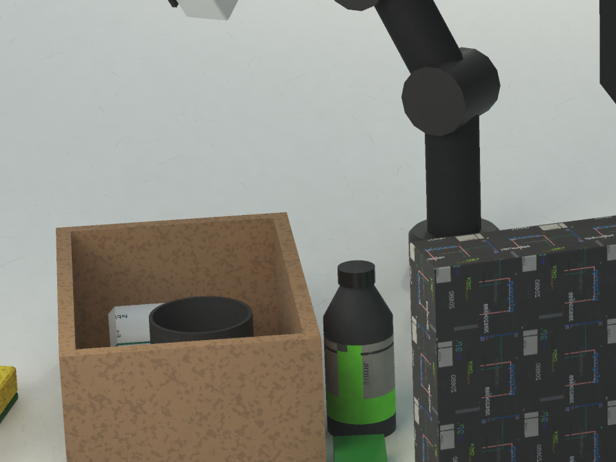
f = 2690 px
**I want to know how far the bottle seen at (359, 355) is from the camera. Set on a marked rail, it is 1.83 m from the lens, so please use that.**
1.83 m

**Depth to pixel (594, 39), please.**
2.8 m

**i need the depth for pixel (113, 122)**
2.59 m

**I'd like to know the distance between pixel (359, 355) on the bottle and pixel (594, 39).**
1.04 m

